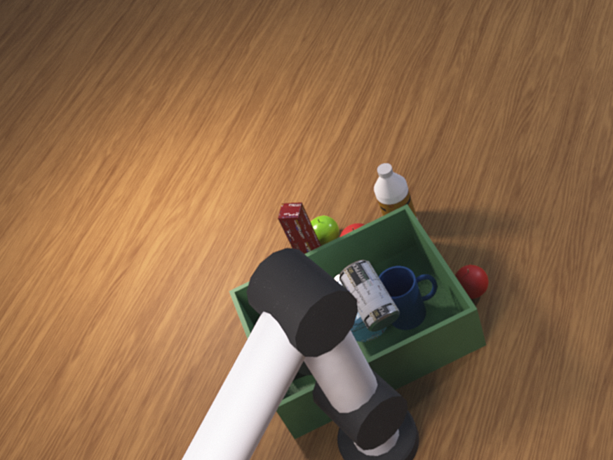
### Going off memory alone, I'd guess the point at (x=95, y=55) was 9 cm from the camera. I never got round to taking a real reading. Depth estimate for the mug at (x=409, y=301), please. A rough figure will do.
162 cm from the camera.

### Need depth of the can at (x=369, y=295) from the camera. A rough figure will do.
156 cm from the camera.

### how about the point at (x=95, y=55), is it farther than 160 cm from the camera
yes

